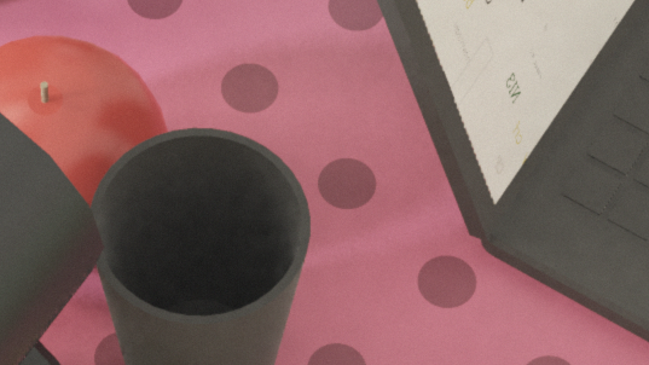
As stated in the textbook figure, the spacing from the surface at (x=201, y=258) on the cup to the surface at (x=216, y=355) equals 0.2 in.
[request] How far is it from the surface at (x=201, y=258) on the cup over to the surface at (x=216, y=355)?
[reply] I think there's been a mix-up: it looks like 0.2 feet, not 0.2 in.
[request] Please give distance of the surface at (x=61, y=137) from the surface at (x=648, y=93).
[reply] 0.7 feet
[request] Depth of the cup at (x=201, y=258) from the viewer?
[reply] 4.2 feet
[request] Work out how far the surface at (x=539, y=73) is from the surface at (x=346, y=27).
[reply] 0.3 feet
